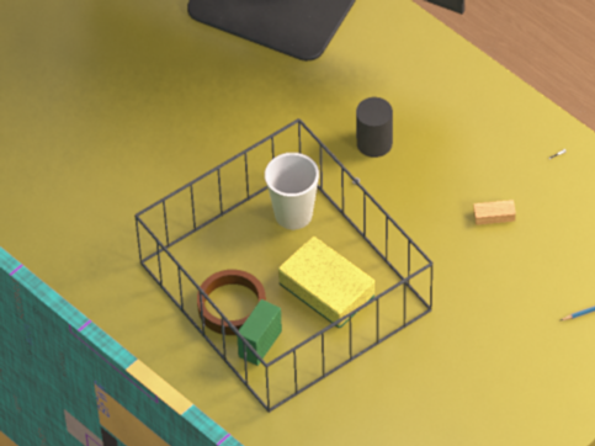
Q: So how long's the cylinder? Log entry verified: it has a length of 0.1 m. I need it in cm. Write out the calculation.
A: True size = 10.0 cm, as given
Answer: 10.0 cm
